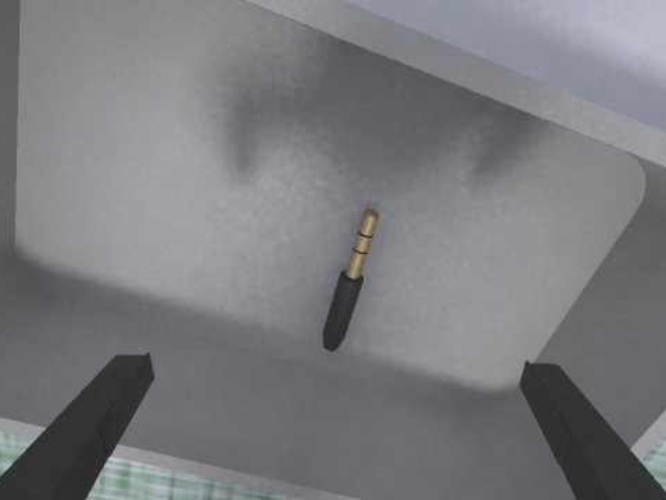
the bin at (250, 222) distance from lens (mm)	177
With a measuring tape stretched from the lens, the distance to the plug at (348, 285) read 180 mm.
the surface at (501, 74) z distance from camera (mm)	94
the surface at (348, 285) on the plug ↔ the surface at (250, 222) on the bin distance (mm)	49
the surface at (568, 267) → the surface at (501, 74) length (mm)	121
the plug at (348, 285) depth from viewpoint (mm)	180
